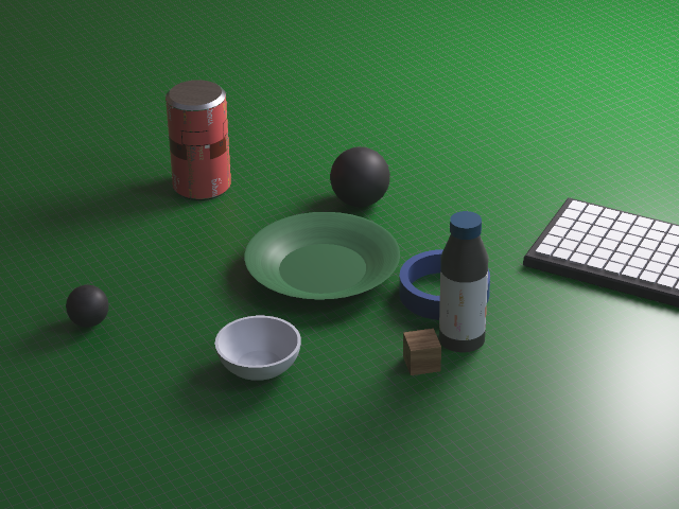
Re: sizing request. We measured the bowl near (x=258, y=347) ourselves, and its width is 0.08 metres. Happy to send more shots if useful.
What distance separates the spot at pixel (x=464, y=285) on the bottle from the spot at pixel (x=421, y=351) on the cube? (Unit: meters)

0.07

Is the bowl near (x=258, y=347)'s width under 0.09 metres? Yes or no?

Yes.

